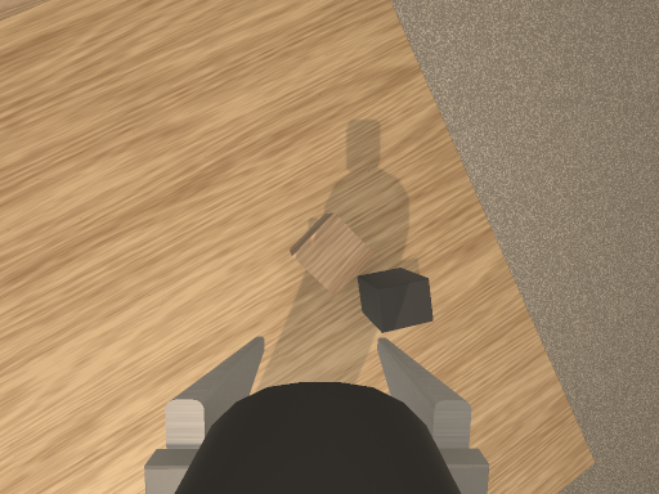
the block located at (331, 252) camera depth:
27 cm
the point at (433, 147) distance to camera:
34 cm
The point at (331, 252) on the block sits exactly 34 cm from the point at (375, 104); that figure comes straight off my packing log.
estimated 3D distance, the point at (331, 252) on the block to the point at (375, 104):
34 cm
